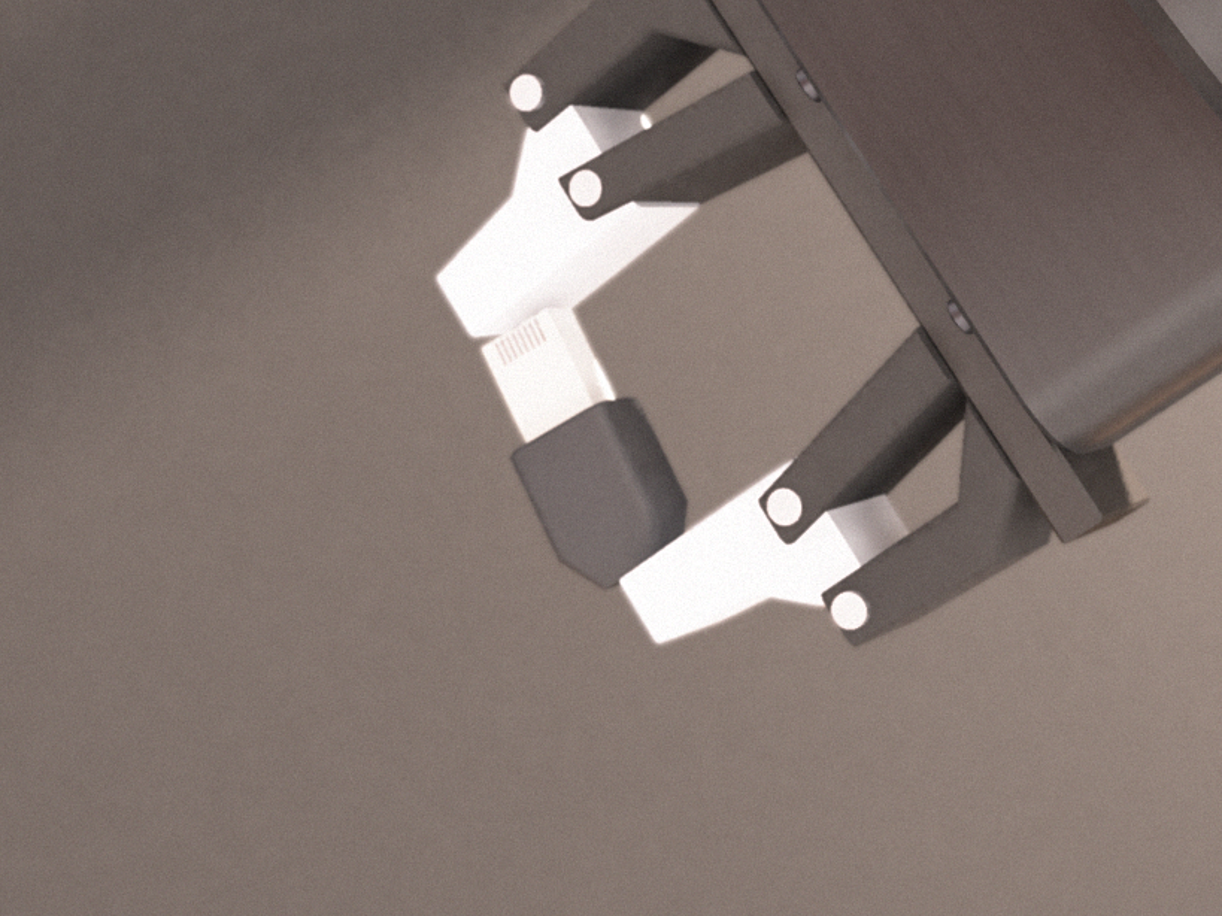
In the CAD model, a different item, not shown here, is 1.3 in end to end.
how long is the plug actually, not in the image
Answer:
1.4 in
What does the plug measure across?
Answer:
0.7 in
